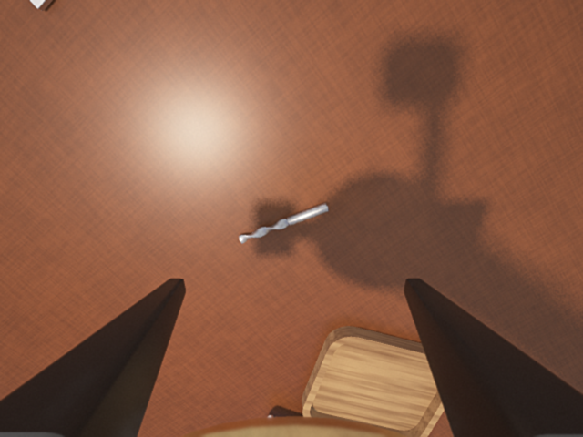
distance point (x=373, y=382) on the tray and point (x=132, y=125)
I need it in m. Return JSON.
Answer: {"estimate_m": 0.281}
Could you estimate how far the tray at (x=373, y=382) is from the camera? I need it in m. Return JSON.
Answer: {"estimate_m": 0.276}
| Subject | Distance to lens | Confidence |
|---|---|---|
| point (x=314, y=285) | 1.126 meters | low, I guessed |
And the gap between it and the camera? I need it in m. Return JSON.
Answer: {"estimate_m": 0.247}
